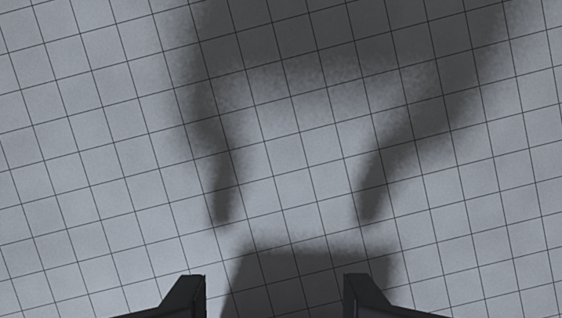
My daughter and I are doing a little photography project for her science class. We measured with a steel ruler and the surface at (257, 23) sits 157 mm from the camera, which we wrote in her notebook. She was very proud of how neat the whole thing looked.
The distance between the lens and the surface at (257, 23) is 157 mm.
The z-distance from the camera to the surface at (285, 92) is 161 mm.
